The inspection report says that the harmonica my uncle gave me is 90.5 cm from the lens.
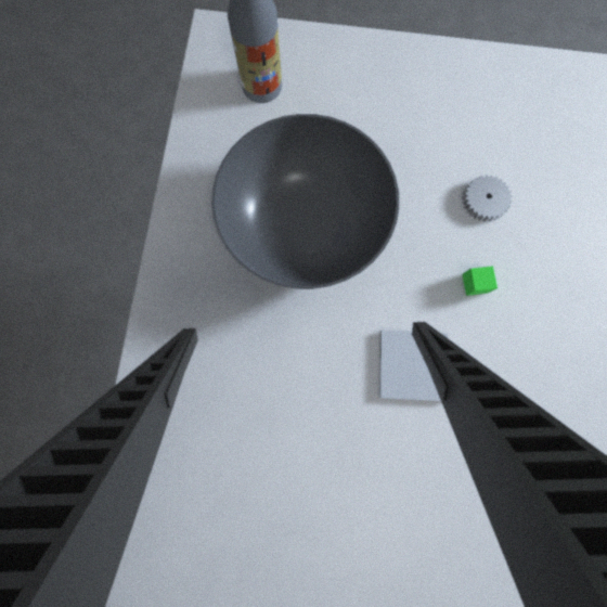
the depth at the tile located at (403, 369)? about 44.2 cm
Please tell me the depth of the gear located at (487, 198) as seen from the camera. about 47.3 cm
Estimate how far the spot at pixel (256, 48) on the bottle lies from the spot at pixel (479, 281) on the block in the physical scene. about 33.3 cm
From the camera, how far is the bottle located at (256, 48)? about 42.7 cm
